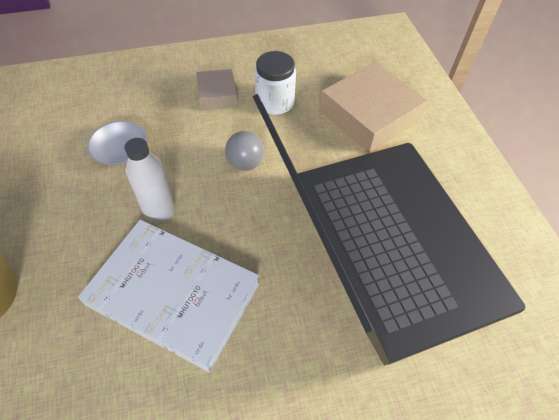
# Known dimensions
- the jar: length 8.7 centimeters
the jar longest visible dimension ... 8.7 centimeters
